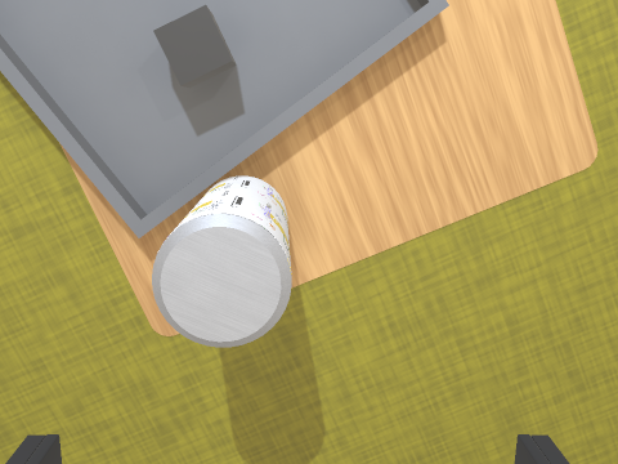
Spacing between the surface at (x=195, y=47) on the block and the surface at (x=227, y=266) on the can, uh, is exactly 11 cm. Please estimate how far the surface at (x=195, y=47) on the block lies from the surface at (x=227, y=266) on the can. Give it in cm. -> 11 cm
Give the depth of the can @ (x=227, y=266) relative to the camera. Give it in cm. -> around 17 cm
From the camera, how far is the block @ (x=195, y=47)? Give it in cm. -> around 23.4 cm
